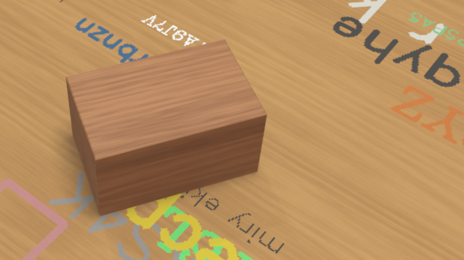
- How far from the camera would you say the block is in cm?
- 22.1 cm
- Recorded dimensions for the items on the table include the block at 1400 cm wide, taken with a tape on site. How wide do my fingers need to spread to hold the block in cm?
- I think there's been a mix-up: it looks like 5.6 cm, not 1400 cm.
